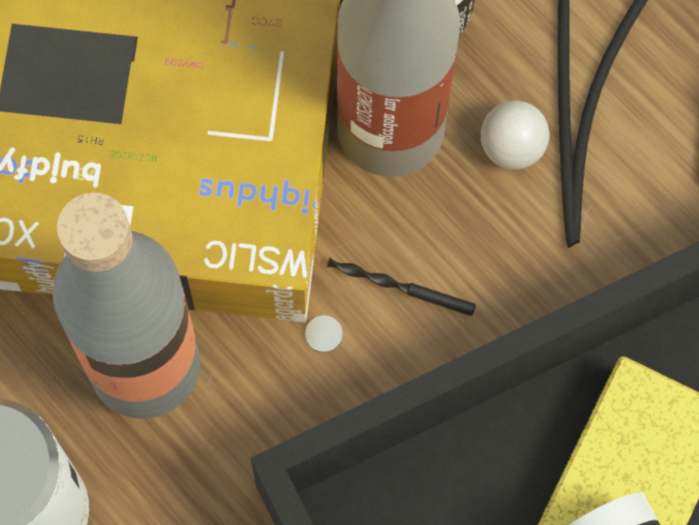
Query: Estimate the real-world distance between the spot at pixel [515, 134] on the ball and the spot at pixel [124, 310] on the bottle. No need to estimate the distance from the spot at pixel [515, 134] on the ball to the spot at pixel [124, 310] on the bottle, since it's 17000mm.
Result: That 17000mm doesn't fit this picture. I'd estimate 270mm.
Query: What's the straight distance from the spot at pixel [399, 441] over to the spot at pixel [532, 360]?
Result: Around 85mm
